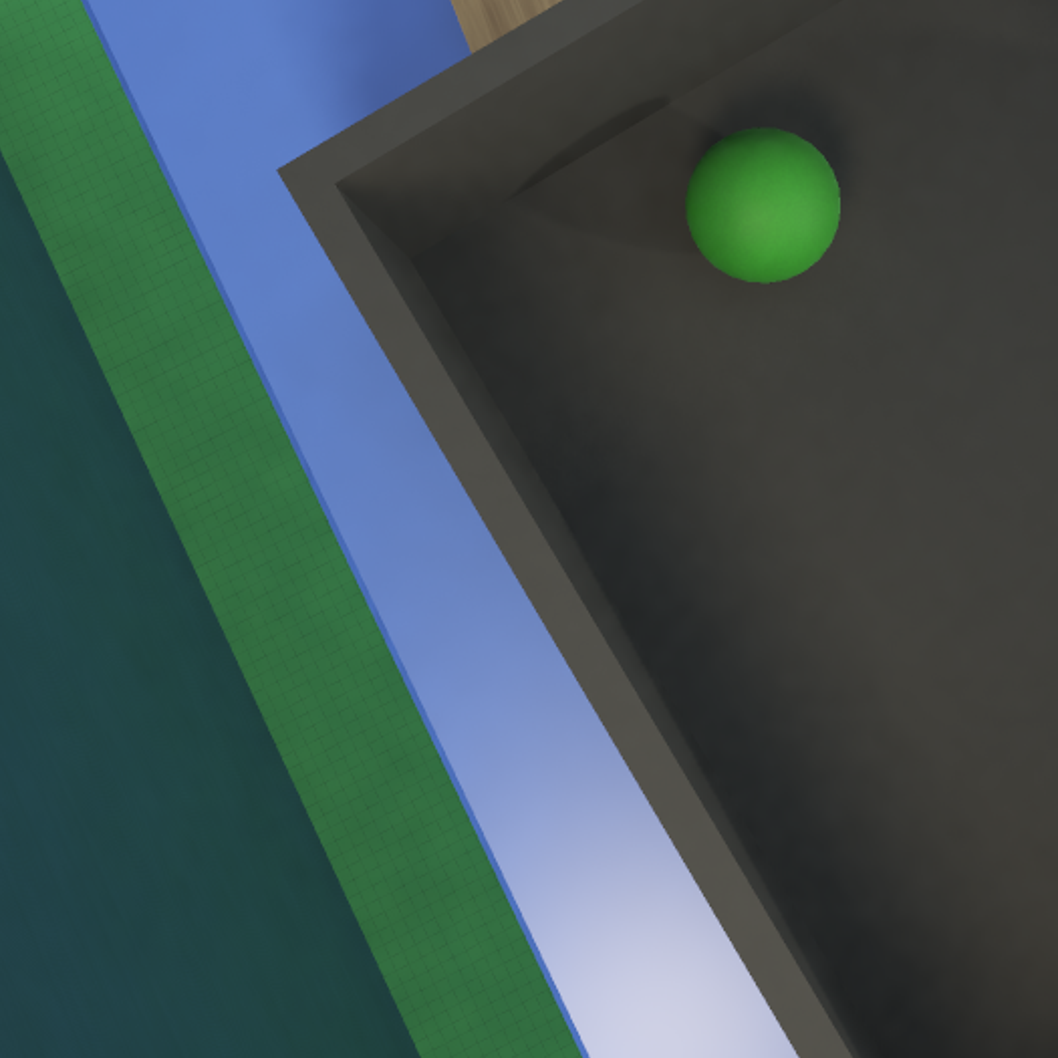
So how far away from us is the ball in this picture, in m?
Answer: Around 0.679m.
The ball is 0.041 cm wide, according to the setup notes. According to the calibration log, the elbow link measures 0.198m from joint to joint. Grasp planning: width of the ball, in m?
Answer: I think there's been a mix-up: it looks like 0.041m, not 0.041 cm.
